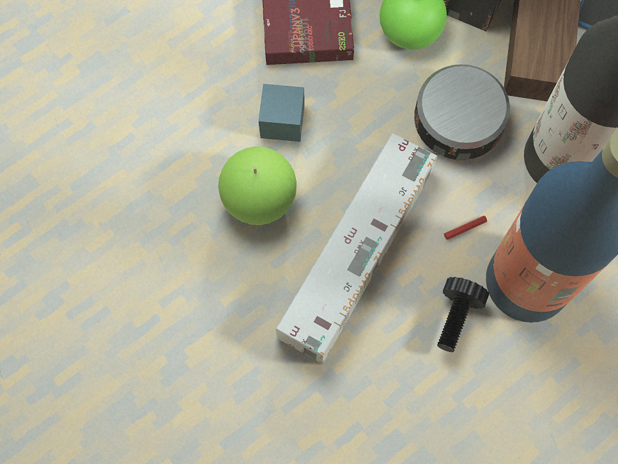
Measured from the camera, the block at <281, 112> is 87 cm away.
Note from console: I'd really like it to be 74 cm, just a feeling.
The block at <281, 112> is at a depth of 87 cm.
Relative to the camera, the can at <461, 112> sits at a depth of 87.3 cm.
